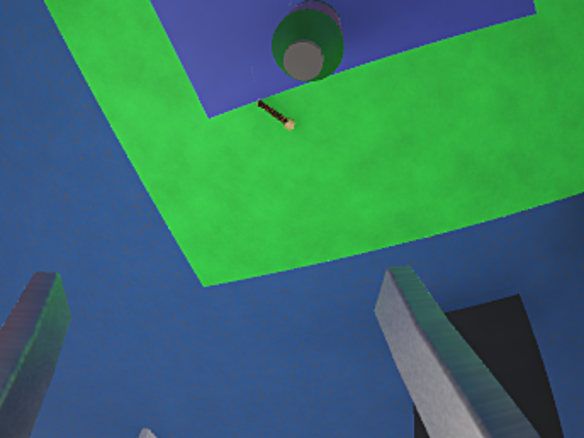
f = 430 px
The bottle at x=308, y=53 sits 30.9 cm from the camera.
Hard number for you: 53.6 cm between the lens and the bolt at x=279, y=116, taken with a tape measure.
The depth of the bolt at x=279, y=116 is 53.6 cm.
